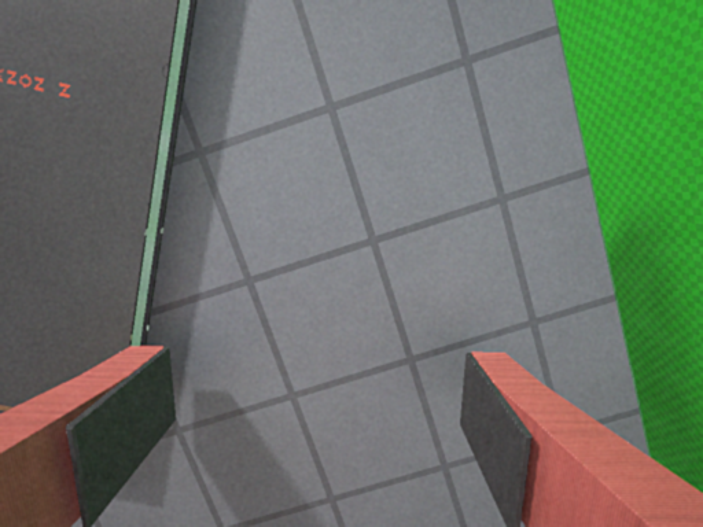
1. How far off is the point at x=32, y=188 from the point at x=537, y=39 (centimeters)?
approximately 15 cm
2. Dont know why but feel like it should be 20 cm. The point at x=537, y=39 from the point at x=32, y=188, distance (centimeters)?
approximately 15 cm
